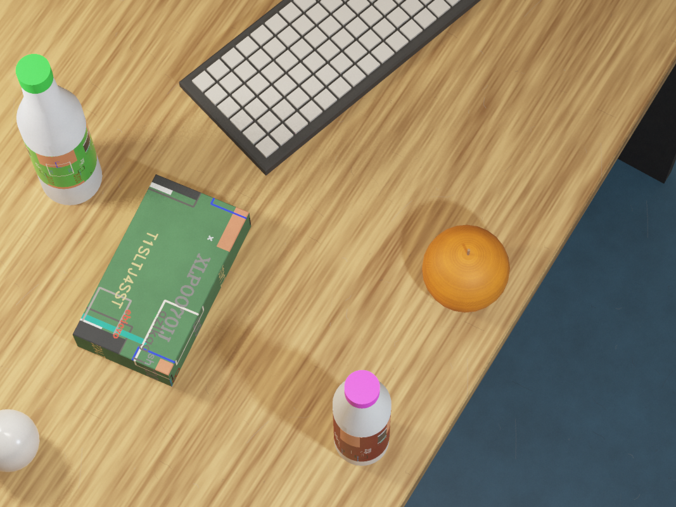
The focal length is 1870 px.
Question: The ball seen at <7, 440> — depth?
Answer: About 1.66 meters

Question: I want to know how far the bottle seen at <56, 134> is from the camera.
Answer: About 1.67 meters

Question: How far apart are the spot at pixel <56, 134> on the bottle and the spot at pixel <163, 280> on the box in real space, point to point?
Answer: About 0.17 meters

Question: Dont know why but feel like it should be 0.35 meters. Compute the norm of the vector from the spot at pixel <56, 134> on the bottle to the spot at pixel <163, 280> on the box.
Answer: About 0.17 meters

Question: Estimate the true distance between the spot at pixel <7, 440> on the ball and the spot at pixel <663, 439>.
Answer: About 0.99 meters

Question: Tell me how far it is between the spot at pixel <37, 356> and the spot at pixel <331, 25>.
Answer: About 0.44 meters

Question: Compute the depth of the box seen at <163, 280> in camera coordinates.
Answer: About 1.74 meters

